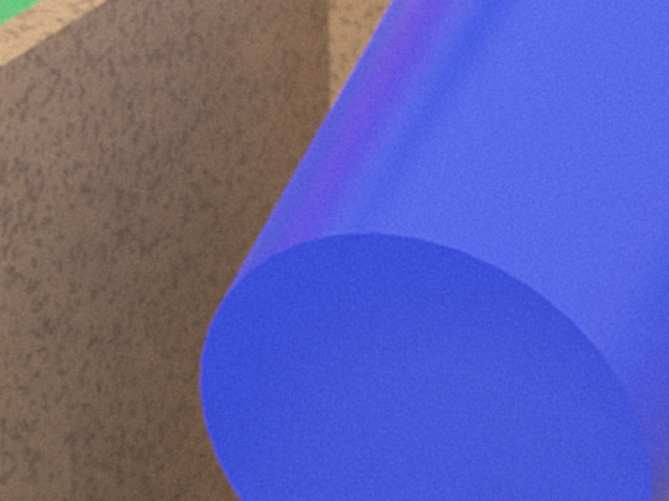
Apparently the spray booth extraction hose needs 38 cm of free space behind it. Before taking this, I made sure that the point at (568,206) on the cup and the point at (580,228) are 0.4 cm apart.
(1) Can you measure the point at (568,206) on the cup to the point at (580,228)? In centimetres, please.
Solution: 0.4
